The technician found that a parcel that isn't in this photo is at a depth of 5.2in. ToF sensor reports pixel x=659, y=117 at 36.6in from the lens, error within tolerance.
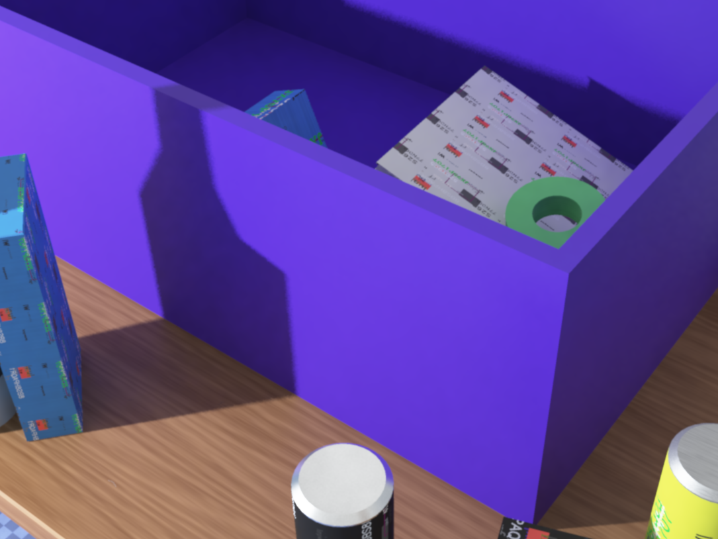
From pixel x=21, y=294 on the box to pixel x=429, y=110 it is 19.5in.
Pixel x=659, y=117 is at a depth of 36.6in.
